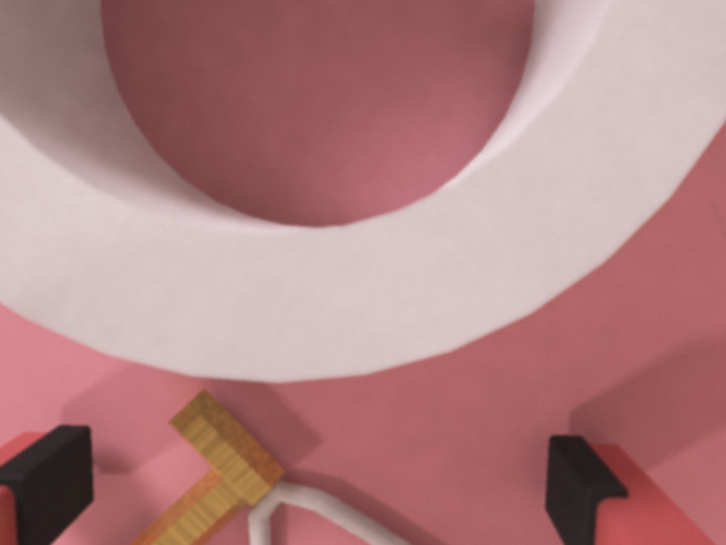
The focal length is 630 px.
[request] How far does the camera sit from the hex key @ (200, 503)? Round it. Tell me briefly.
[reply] 11 cm, roughly.
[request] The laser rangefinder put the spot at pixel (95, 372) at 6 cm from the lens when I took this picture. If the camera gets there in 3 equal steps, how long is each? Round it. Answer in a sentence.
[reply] That would be 2 cm.
